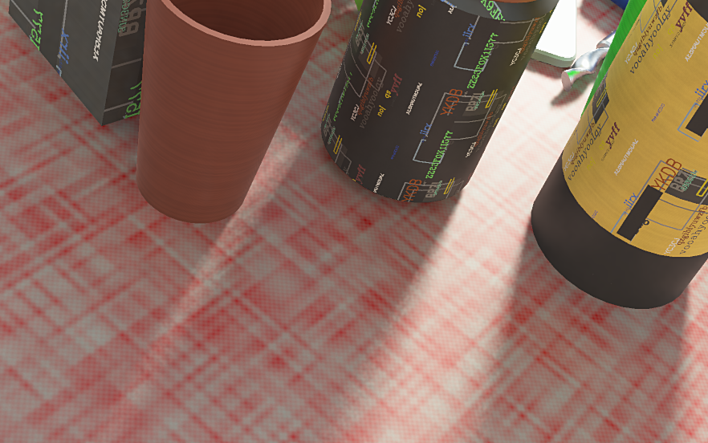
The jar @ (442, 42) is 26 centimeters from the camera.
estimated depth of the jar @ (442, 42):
26 centimeters.
